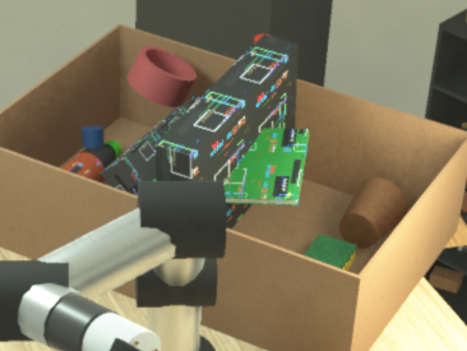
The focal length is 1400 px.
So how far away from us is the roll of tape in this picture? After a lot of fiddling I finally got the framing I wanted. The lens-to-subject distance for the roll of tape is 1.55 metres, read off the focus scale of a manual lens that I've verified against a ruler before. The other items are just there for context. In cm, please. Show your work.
Distance ≈ 155.0 cm (your figure)
No estimate is needed, so the answer is 155.0 cm.
